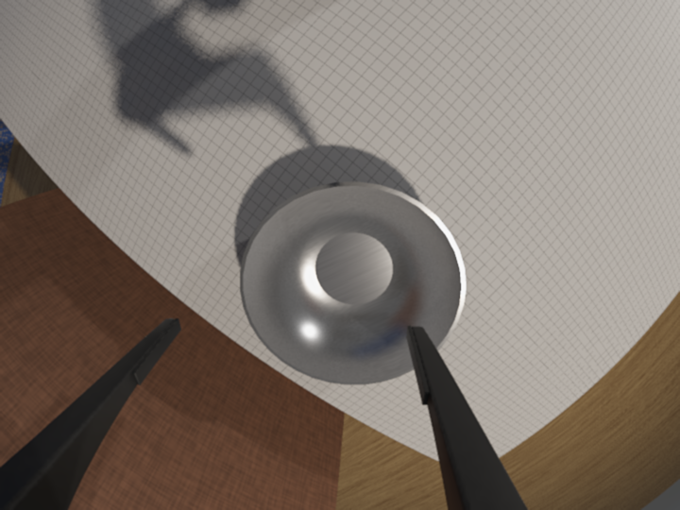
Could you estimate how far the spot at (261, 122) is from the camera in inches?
10.2 in or so.
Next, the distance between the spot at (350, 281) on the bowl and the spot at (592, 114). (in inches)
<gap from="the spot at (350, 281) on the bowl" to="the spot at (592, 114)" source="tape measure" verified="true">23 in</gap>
That's given as 23 in.
